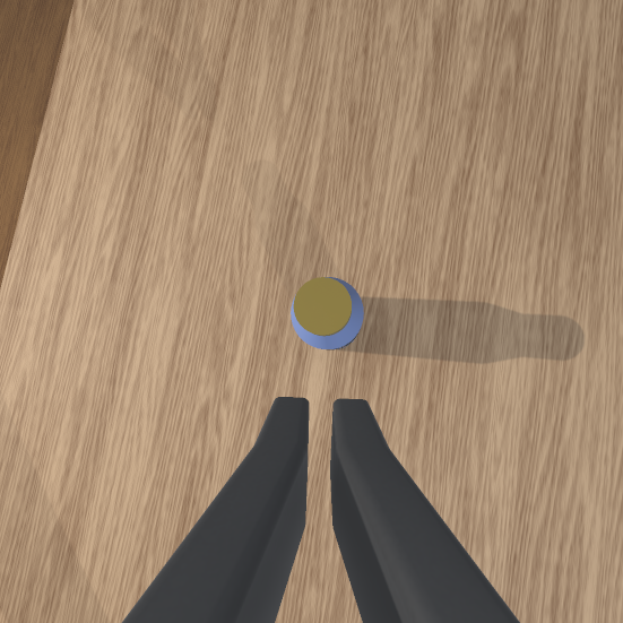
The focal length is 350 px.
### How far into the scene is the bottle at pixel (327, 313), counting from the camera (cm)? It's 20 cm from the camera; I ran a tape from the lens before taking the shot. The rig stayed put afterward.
20 cm

